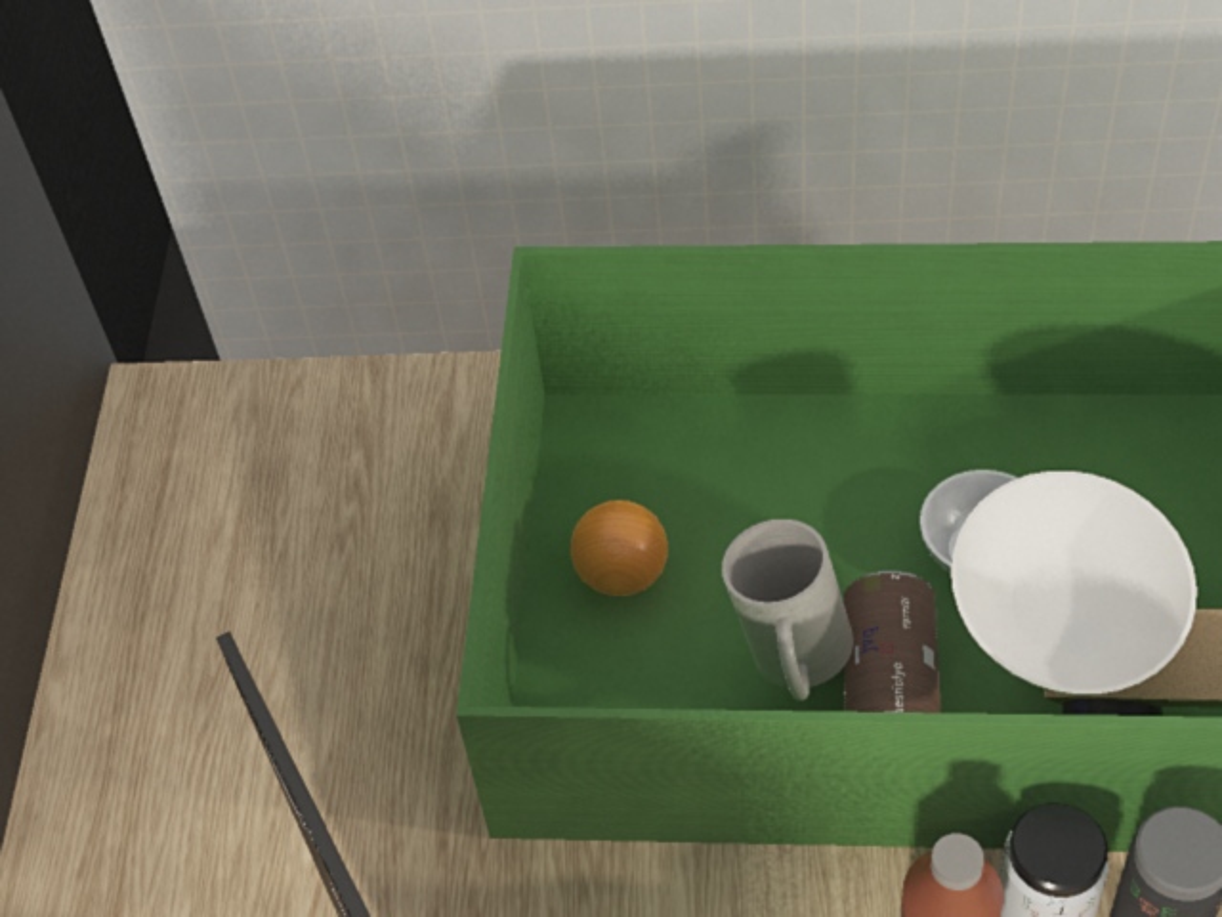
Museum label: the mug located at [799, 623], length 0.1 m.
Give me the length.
0.1 m
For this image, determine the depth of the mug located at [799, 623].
1.1 m
